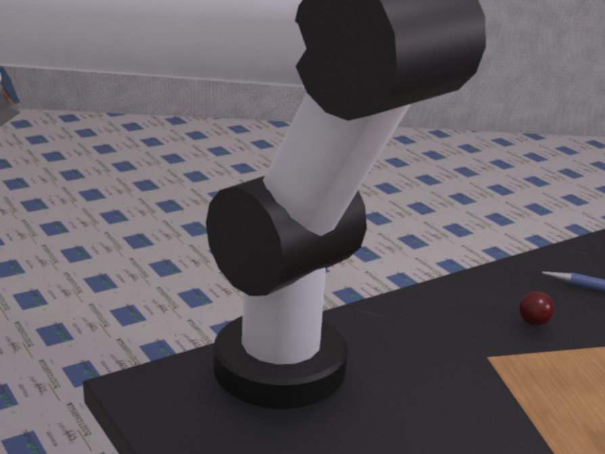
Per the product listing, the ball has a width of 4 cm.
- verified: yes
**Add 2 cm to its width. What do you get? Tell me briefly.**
That would be 6 cm.

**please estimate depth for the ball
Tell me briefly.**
The depth of the ball is 103.5 cm.

